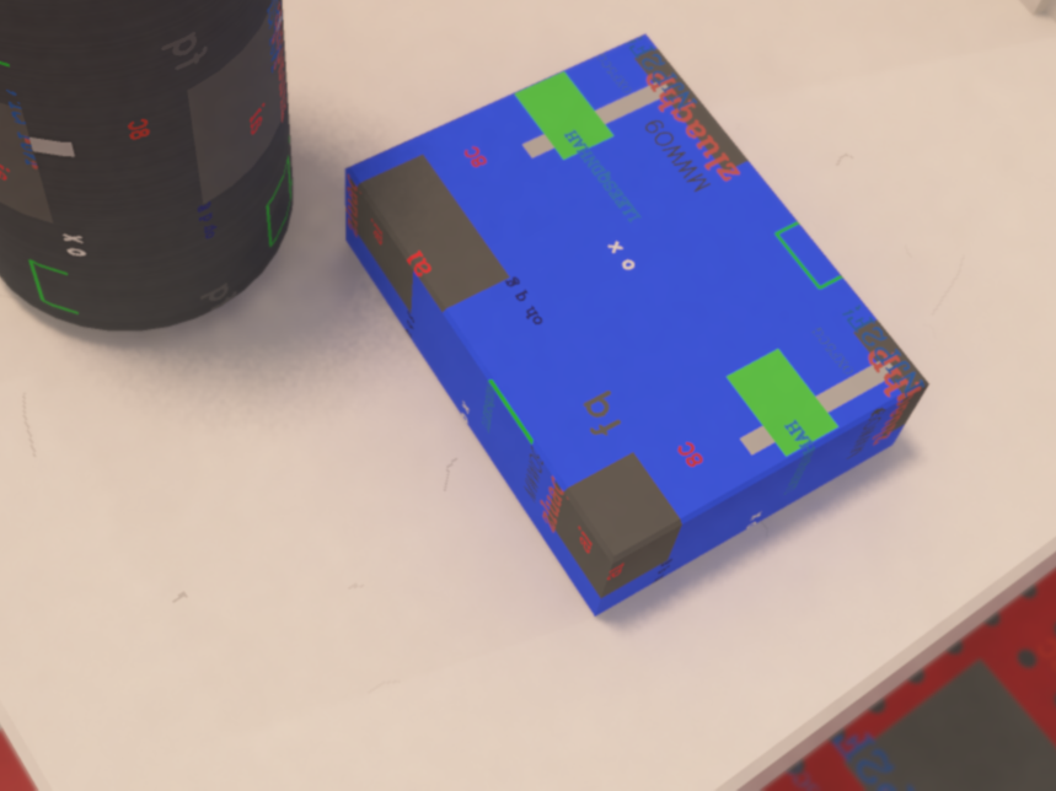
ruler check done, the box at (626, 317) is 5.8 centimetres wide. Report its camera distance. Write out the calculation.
Real size ~ 5.8 cm (given)
Edge pixels: (460, 411), (780, 200)
Size in pixels = sqrt((780 - 460)**2 + (411 - 200)**2) = 383 px
Focal length ~ 1720 px
Distance = focal length * real size / size in pixels = 1720 * 5.8 / 383 = 26.0 cm
